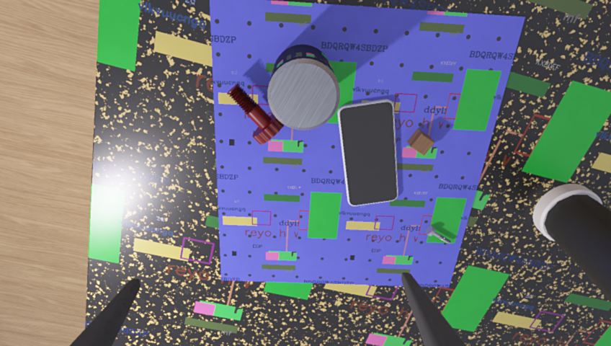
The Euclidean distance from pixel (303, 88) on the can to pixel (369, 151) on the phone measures 0.176 metres.
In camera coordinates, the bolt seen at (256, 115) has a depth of 0.479 metres.
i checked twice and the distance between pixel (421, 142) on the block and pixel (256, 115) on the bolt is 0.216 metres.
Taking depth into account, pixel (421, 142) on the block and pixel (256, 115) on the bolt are 0.216 metres apart.
